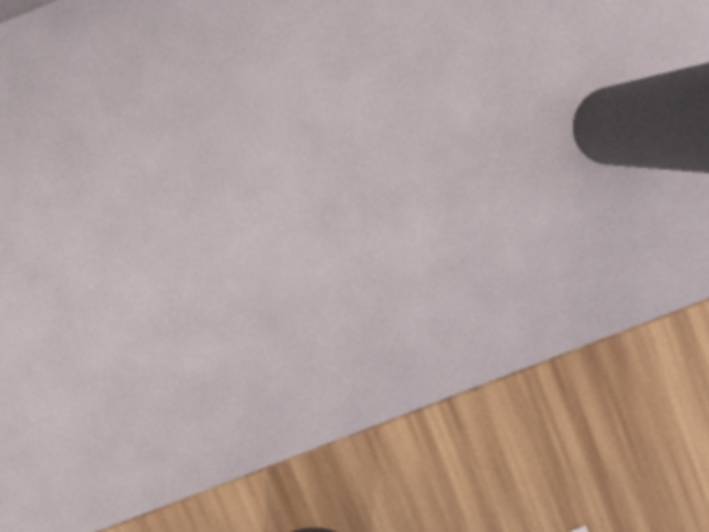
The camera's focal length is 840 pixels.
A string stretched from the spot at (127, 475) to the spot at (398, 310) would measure 38.5 centimeters.
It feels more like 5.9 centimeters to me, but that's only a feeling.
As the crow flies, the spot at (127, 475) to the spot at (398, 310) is 38.5 centimeters.
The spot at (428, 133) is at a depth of 96.3 centimeters.
